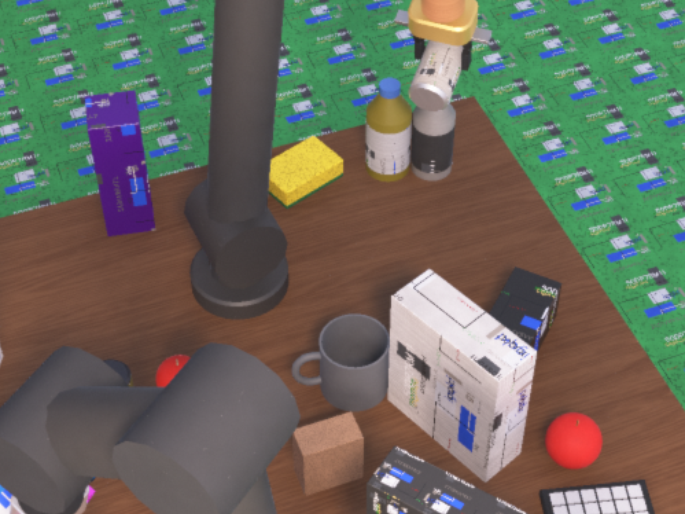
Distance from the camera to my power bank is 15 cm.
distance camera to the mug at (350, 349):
179 cm
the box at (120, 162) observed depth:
185 cm
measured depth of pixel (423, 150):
199 cm
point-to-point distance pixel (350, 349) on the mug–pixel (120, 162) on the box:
40 cm
